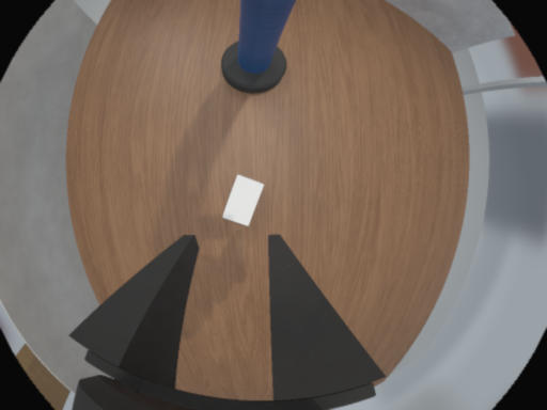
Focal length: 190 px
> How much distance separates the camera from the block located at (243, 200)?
0.212 m
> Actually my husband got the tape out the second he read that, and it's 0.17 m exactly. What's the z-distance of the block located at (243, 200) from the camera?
0.17 m
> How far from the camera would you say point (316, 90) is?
0.19 m
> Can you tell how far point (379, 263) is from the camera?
0.259 m
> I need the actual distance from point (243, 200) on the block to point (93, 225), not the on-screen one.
0.216 m
